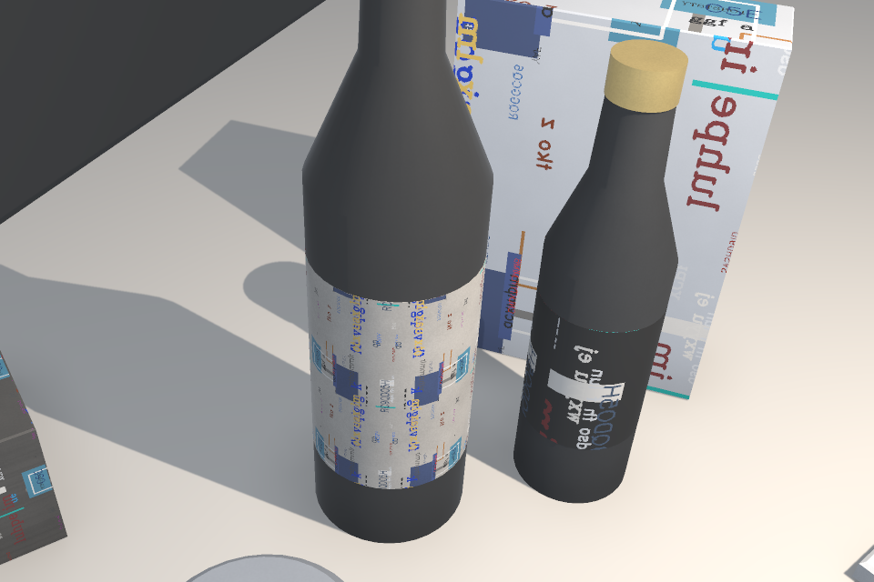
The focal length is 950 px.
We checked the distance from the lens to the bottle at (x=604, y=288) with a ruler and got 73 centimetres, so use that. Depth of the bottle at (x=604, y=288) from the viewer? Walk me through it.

Distance from the camera ≈ 73.0 cm, as given
There's nothing to calculate: the depth is 73.0 cm.
